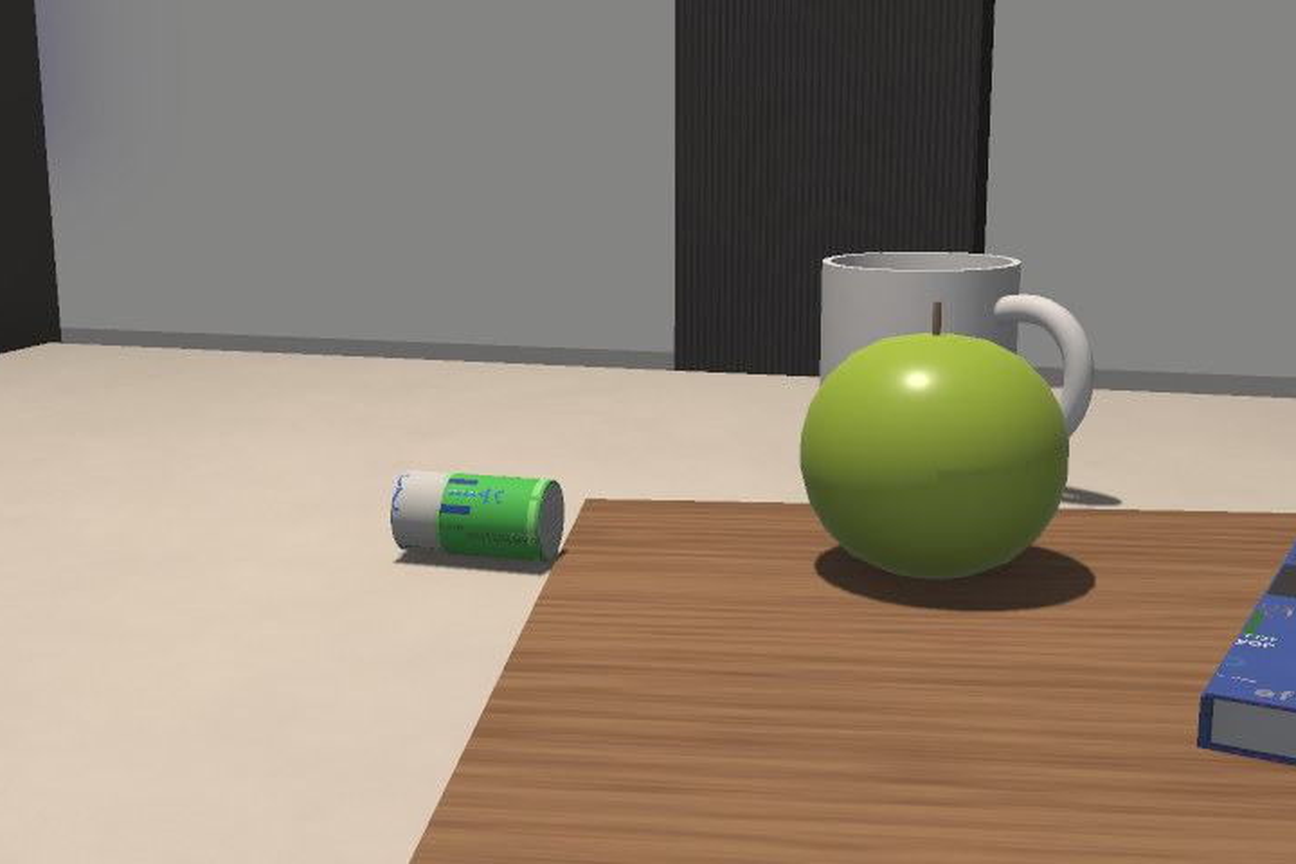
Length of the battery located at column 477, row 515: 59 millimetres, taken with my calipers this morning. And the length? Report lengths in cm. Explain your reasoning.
Actual size = 5.9 cm (as stated)
So the length is 5.9 cm.
